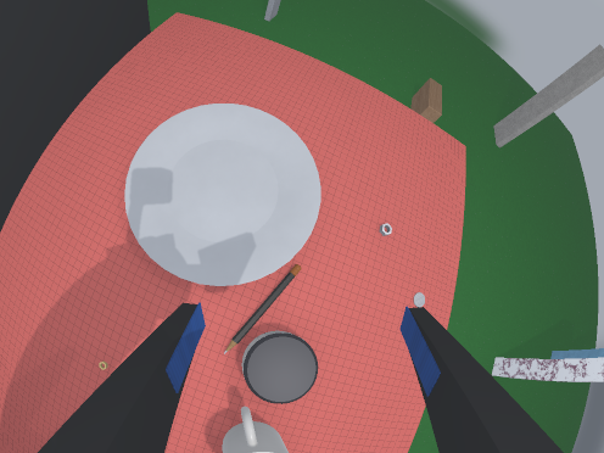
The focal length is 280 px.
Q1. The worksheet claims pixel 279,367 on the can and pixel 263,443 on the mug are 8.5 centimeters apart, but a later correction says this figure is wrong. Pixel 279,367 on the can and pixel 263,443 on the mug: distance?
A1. 8.9 centimeters

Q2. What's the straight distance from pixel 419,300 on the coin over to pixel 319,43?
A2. 203 centimeters

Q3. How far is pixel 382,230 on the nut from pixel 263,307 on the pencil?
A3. 19.9 centimeters

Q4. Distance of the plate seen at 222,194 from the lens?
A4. 34.5 centimeters

